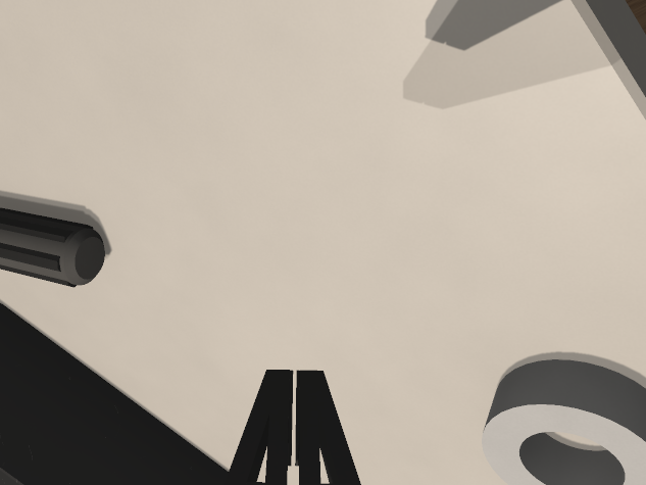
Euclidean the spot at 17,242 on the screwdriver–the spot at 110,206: 1.7in
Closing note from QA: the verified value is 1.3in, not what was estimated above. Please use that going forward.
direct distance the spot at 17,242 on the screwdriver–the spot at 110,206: 1.3in
